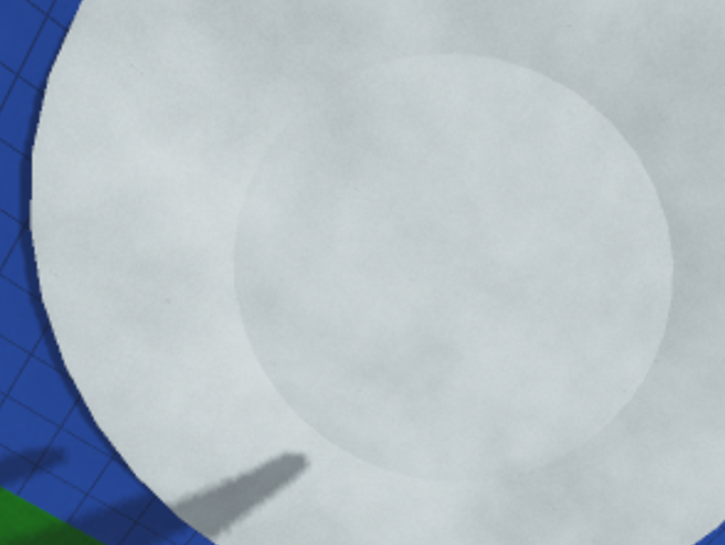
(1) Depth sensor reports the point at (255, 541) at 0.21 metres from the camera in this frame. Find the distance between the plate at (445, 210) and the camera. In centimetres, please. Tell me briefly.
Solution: The camera is separated from the plate at (445, 210) by 18.3 cm.
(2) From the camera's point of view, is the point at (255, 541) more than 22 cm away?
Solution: nope
